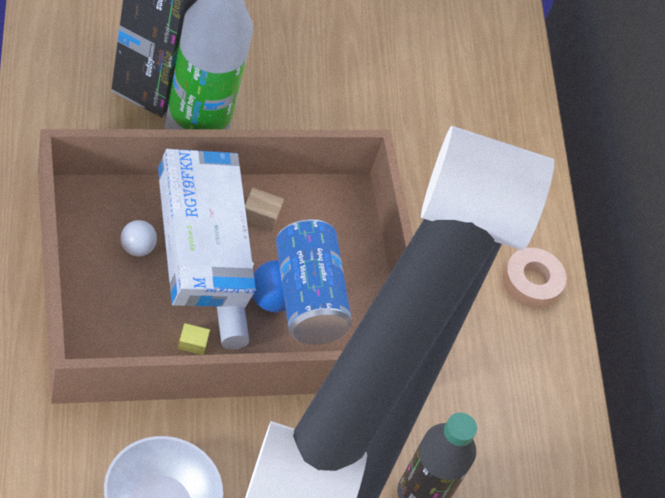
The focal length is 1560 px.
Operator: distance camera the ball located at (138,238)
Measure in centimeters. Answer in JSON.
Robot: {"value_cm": 170}
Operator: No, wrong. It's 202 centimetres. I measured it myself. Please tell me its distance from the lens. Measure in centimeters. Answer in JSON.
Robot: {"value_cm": 202}
